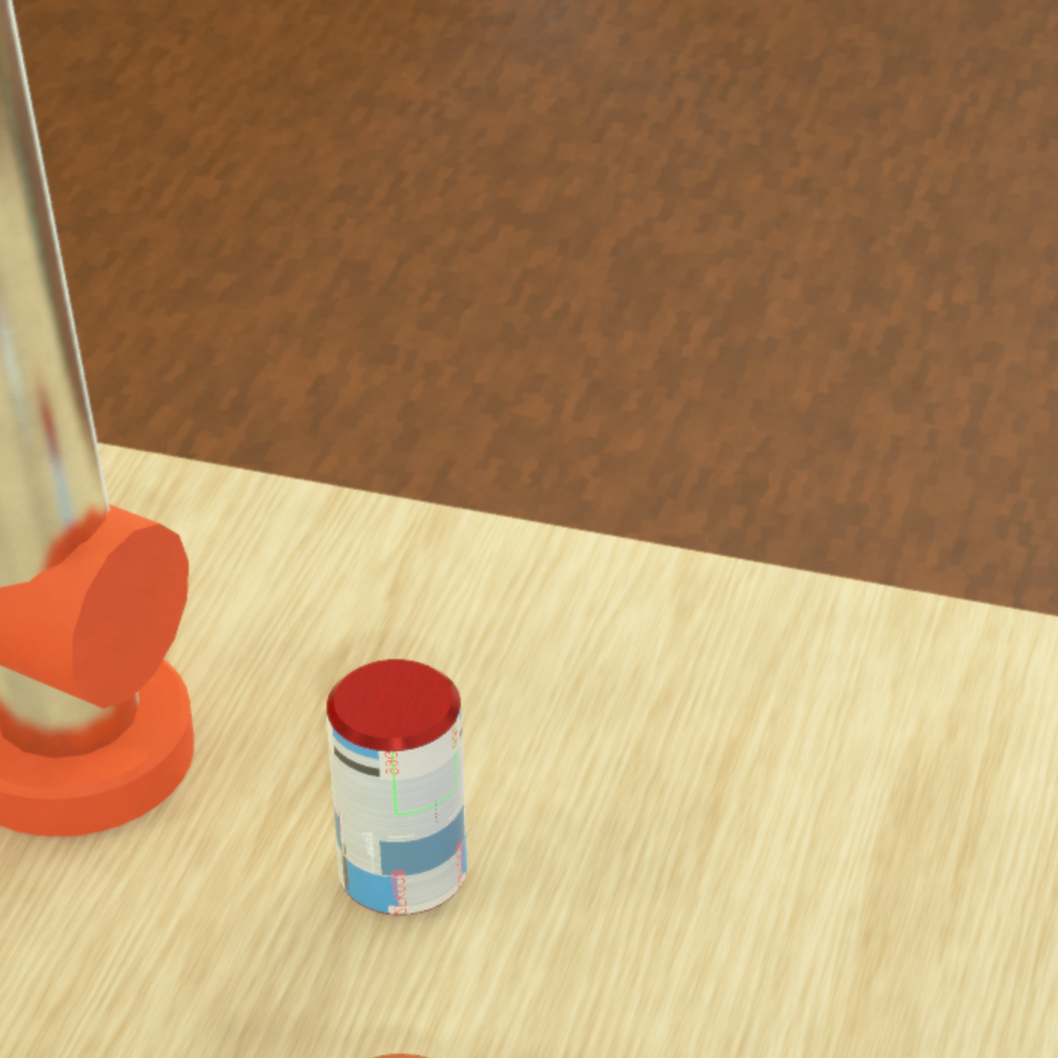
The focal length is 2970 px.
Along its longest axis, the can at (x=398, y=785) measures 0.4 feet.
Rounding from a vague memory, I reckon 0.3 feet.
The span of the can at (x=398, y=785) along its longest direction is 0.4 feet.
